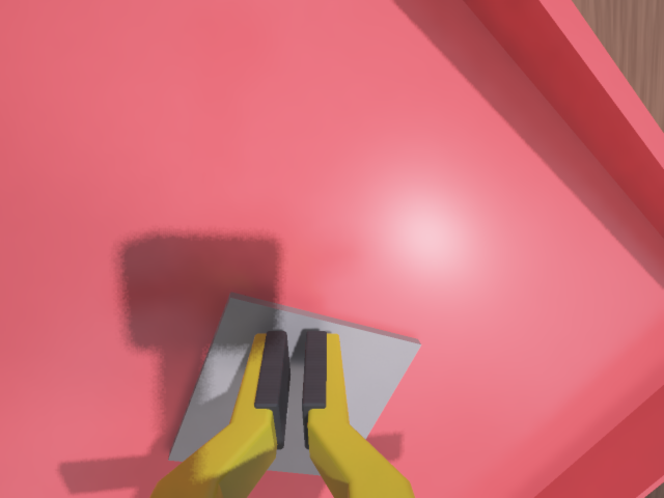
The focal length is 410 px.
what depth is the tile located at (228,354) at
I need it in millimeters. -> 123 millimeters
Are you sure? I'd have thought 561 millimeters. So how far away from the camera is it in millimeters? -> 123 millimeters
